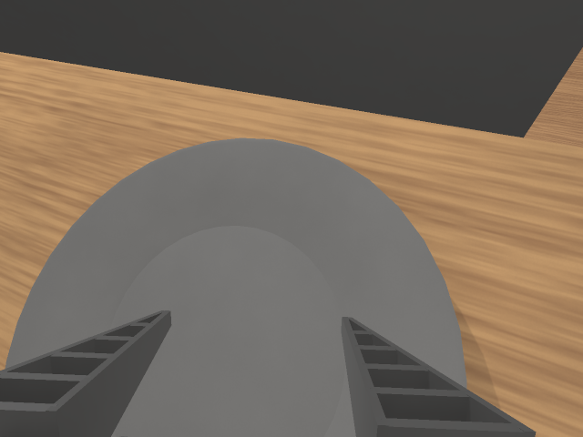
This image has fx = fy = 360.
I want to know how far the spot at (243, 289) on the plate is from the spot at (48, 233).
about 169 millimeters
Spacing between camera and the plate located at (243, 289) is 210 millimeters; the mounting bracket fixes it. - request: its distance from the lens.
210 millimeters
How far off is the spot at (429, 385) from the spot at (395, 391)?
about 17 millimeters
